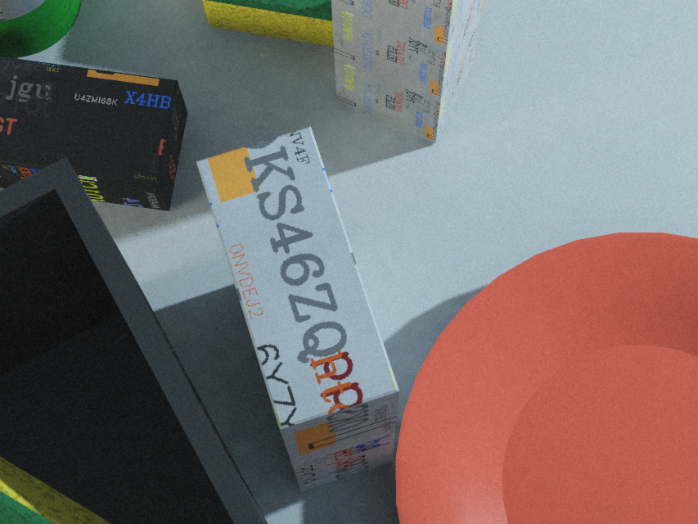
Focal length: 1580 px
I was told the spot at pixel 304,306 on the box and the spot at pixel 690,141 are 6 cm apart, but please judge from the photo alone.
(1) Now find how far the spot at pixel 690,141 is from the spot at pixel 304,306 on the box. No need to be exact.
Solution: From the spot at pixel 304,306 on the box to the spot at pixel 690,141 it is 26 cm.
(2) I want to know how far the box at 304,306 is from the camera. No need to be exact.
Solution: Measured from the camera, the box at 304,306 is 51 cm away.
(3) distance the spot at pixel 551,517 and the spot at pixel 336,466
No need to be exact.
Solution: From the spot at pixel 551,517 to the spot at pixel 336,466 it is 10 cm.
